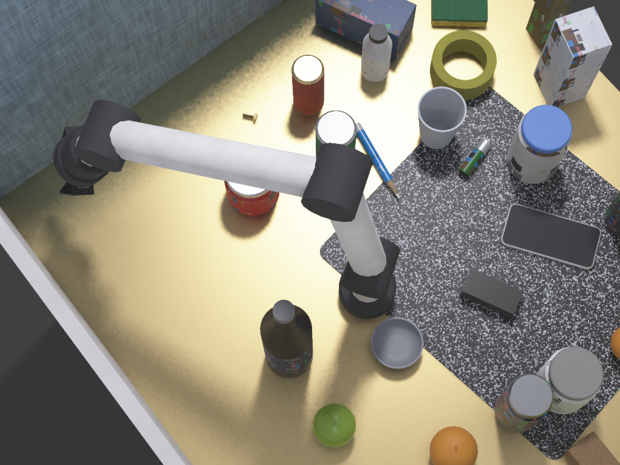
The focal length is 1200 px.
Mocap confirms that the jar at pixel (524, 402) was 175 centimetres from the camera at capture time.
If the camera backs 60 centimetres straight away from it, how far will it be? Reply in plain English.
It works out to 235 centimetres.
